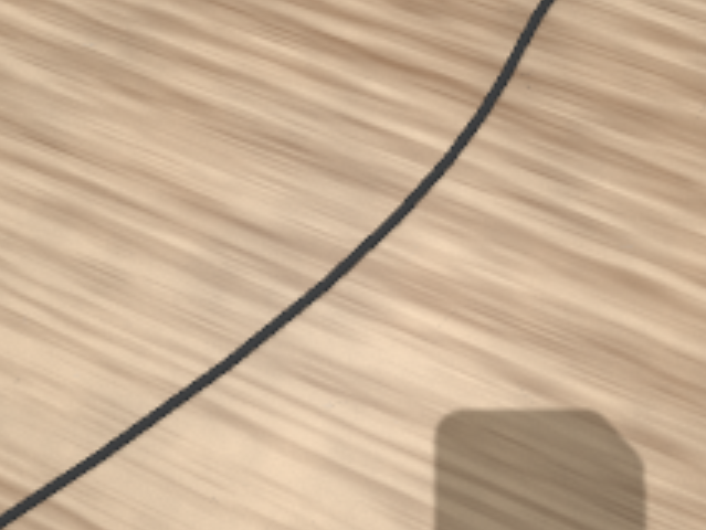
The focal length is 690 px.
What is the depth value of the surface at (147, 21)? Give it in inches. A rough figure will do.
9
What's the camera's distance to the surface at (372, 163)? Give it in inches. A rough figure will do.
9
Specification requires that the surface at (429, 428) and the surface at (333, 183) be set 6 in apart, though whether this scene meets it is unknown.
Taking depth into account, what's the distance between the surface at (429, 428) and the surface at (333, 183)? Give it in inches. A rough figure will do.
3
